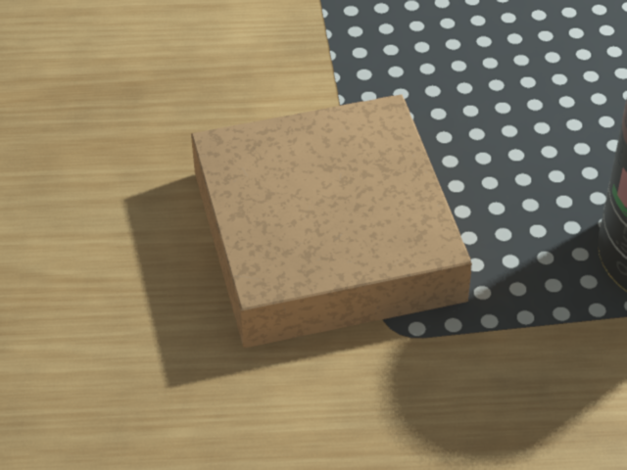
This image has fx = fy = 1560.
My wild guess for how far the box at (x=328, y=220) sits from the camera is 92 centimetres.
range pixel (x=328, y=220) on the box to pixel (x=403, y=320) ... 5.9 centimetres
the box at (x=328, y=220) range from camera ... 74.3 centimetres
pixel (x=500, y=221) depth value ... 78.2 centimetres
